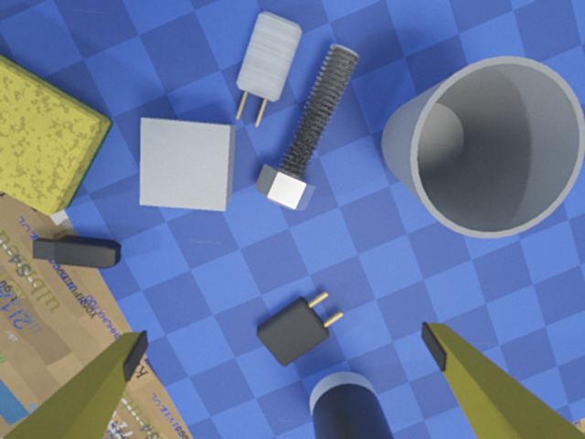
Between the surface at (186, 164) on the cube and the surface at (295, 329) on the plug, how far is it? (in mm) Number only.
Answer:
138
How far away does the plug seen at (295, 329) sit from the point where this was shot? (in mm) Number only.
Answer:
298
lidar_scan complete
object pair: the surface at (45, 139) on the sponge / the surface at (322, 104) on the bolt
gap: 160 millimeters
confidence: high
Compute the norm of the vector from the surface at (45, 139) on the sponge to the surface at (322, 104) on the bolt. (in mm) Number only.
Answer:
160
